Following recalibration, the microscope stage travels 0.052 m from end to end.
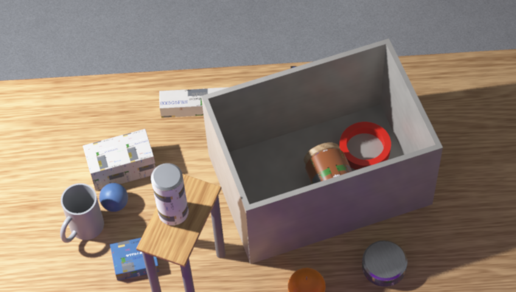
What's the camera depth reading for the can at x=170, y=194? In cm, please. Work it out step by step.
True span: about 5.1 cm
Endpoints: (155, 197), (185, 191)
Apparent span = sqrt((185 - 155)^2 + (197 - 191)^2) = 31 px
Focal length: about 1290 px
Depth = focal length * true span / apparent span = 1290 * 5.1 / 31 = 212.2 cm
